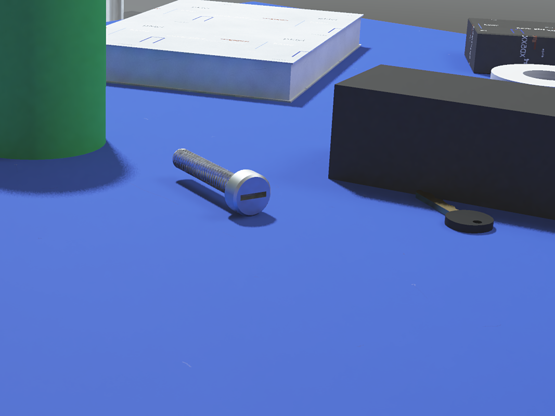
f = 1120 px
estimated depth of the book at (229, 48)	71.7 centimetres
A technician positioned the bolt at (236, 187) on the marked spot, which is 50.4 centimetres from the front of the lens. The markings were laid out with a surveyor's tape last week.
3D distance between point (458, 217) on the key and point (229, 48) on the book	29.8 centimetres
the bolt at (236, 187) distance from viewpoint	50.4 centimetres
